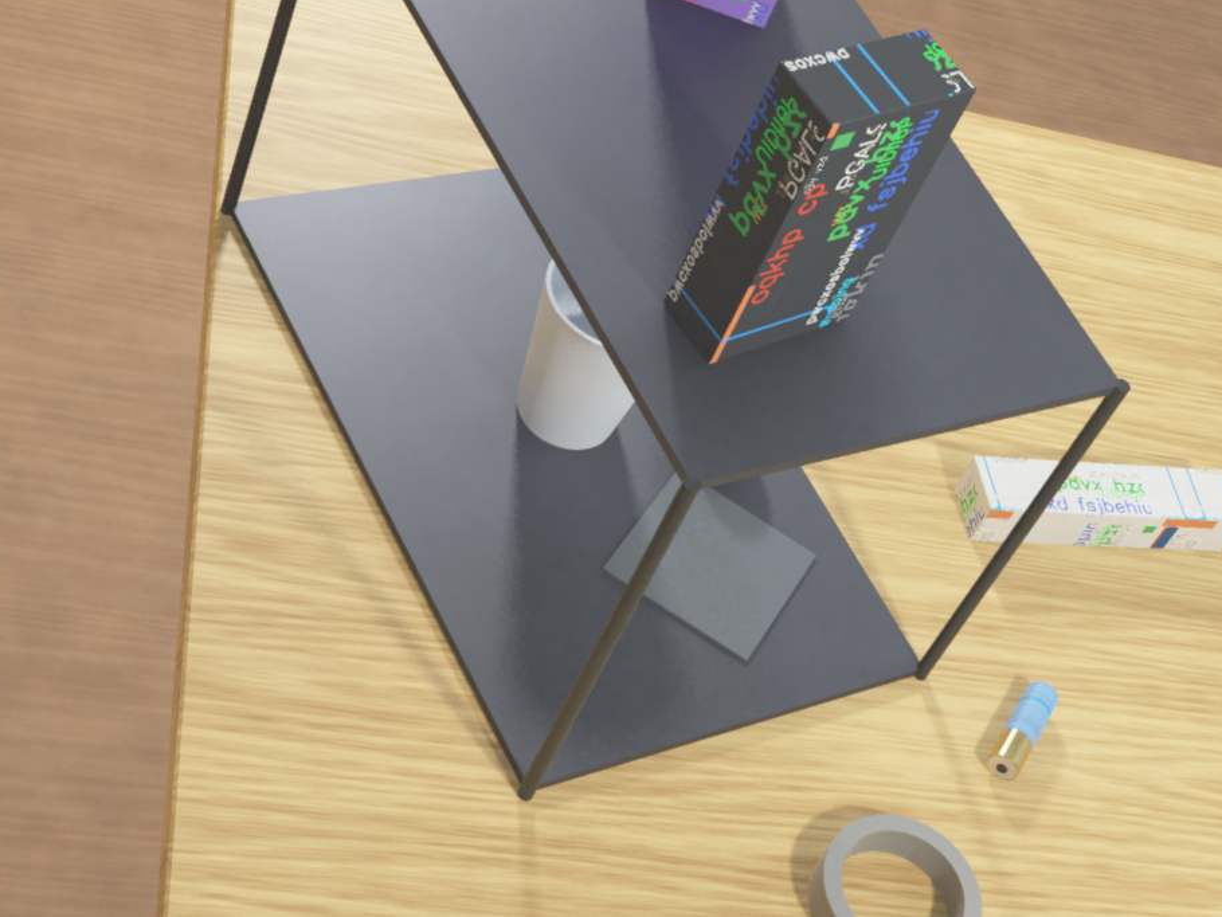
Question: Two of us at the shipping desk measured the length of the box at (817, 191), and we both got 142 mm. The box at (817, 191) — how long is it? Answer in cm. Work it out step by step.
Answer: Physical size ≈ 14.2 cm (your figure)
So the length is 14.2 cm.
